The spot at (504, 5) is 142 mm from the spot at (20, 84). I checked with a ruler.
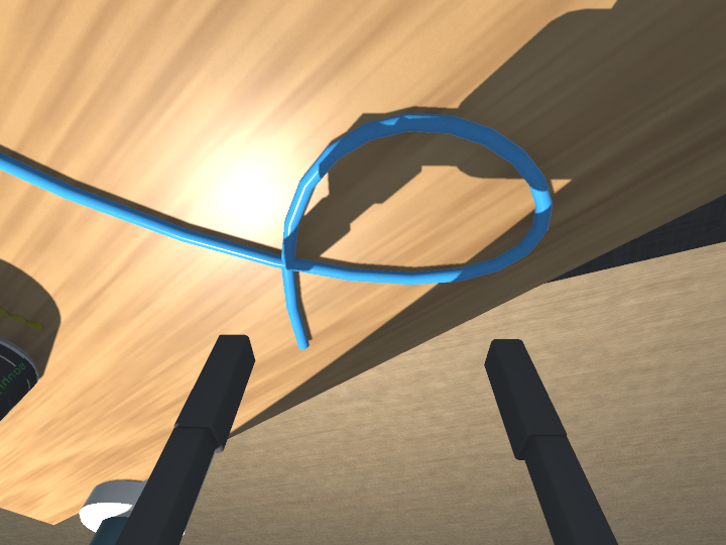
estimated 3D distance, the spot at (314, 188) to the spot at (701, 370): 1660 mm
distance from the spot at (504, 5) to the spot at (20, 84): 142 mm
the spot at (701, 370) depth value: 1198 mm
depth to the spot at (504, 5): 89 mm
